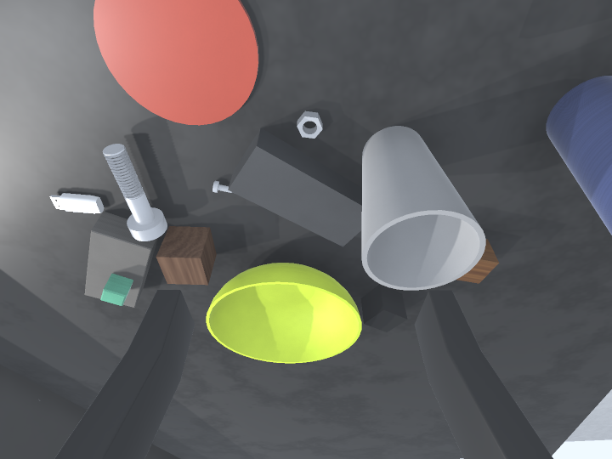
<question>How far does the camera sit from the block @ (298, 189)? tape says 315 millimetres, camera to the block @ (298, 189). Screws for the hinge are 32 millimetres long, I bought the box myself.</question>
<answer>315 millimetres</answer>
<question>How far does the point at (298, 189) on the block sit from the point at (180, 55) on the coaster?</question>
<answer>139 millimetres</answer>
